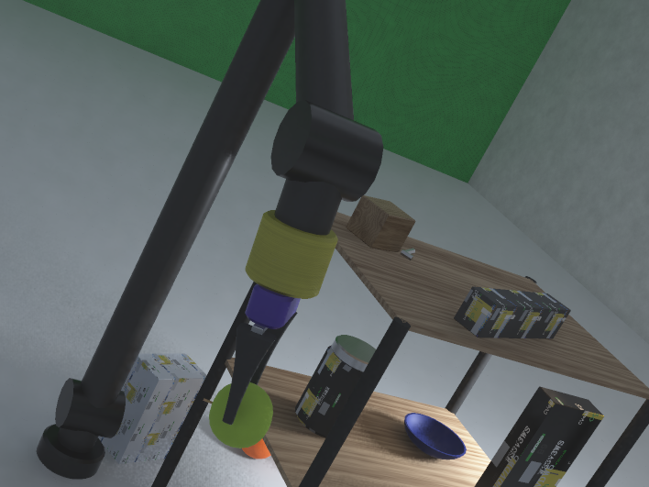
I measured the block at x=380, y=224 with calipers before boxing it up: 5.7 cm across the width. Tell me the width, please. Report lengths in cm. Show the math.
Physical size = 5.7 cm, as given
So the width is 5.7 cm.
